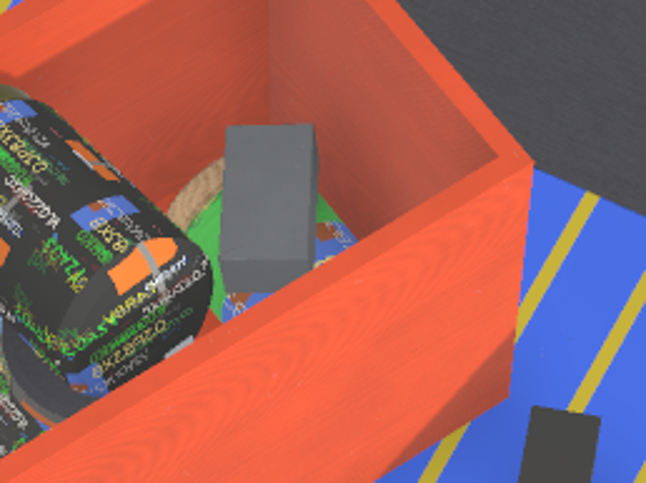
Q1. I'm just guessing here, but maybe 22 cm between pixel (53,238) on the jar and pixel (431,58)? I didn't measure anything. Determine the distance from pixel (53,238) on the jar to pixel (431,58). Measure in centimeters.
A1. 19 cm

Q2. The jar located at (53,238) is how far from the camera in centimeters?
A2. 167 cm

